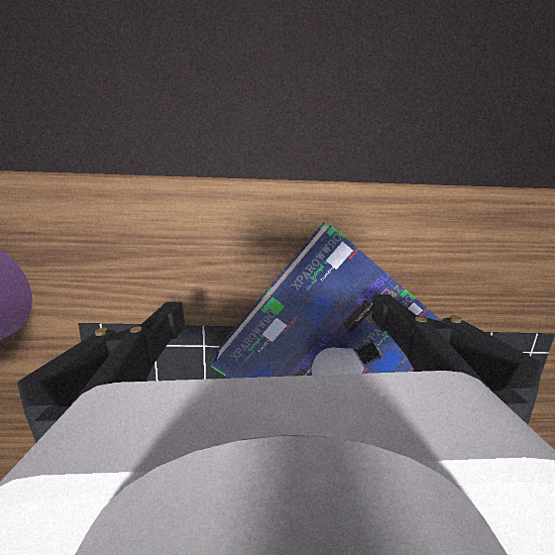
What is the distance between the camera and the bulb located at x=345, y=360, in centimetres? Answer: 17.4 cm
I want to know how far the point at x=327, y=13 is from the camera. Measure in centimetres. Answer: 77.7 cm
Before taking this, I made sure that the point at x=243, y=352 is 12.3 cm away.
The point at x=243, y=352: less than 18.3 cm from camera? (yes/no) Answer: Yes
